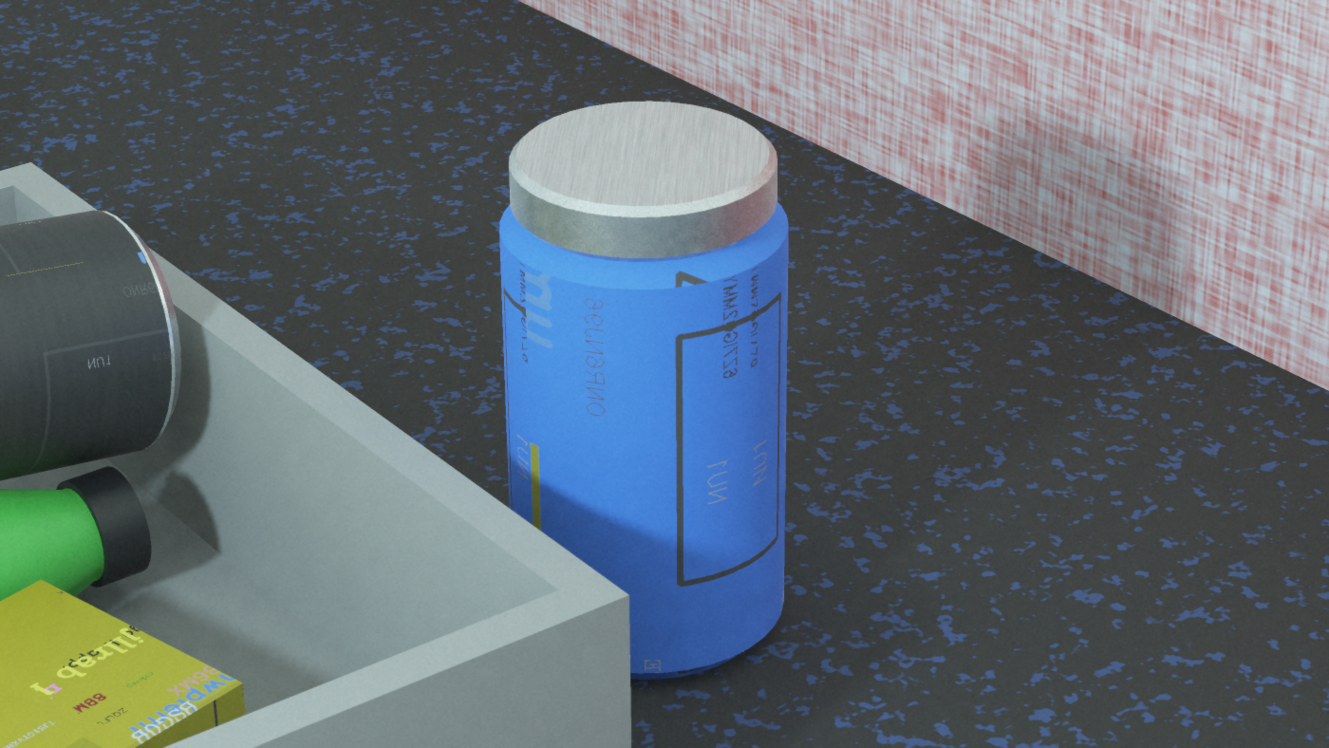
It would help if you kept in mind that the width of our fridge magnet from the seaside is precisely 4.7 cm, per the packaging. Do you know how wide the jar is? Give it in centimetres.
7.1
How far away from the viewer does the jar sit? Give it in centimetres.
77.2
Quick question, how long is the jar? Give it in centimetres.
14.9
